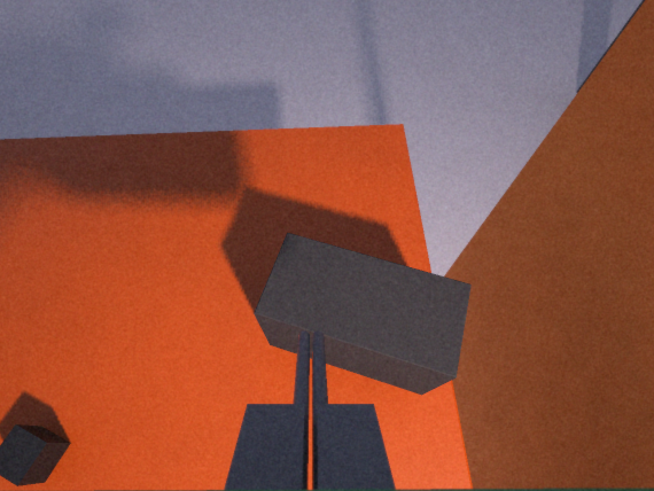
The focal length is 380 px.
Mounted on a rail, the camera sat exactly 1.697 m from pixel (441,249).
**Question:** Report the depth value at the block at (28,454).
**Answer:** The scene depth at the block at (28,454) is 0.347 m.

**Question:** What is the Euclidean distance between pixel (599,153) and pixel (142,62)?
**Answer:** As the crow flies, pixel (599,153) to pixel (142,62) is 2.415 m.

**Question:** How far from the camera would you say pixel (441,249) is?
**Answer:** Pixel (441,249) sits 1.697 m from the camera.

